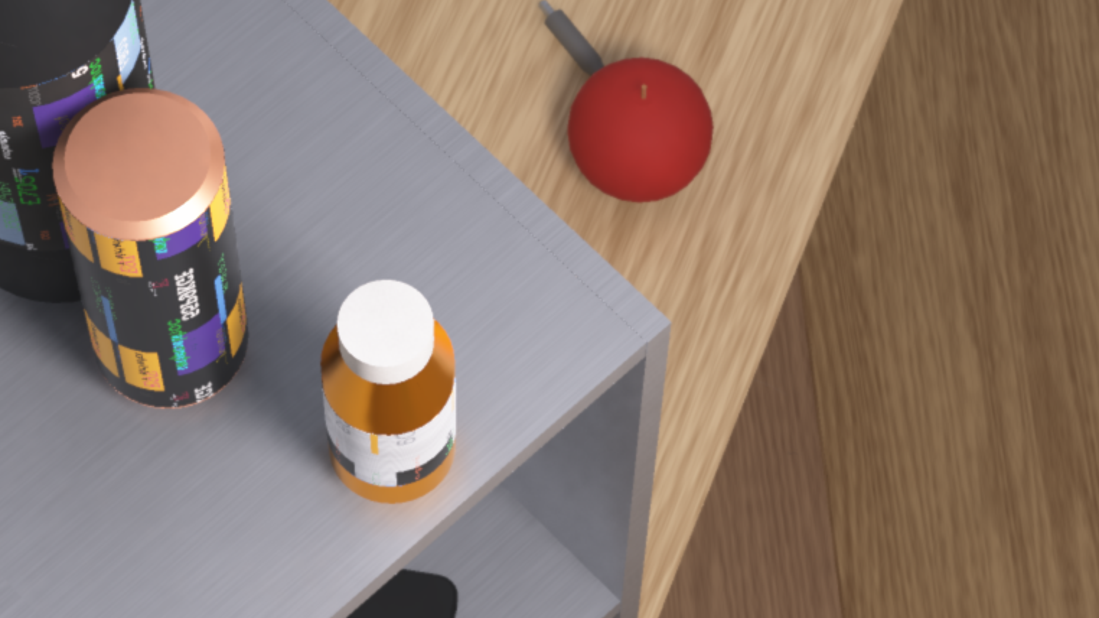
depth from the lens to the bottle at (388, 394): 110.8 centimetres.
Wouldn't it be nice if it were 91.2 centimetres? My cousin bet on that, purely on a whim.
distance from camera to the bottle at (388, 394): 110.8 centimetres.
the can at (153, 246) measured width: 5.2 centimetres.
